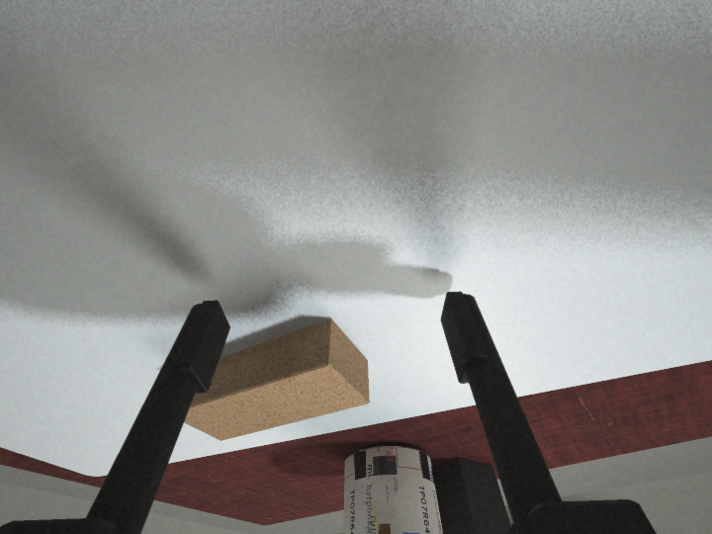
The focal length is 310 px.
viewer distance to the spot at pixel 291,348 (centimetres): 14.9
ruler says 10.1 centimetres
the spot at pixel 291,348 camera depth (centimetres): 10.1
